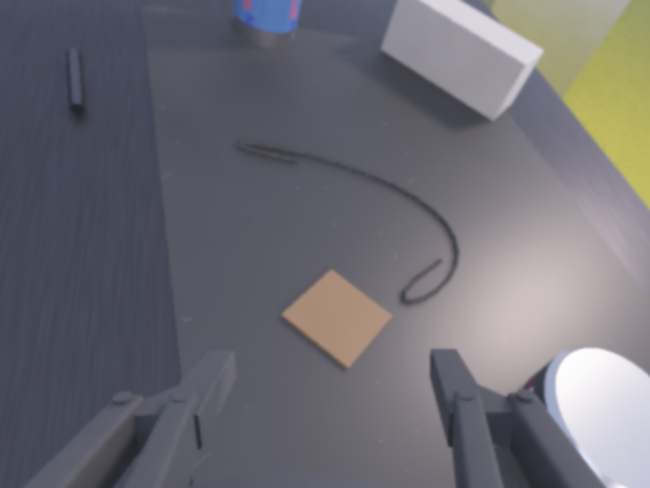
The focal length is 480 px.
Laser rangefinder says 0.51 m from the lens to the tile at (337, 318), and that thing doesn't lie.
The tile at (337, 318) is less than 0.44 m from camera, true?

no

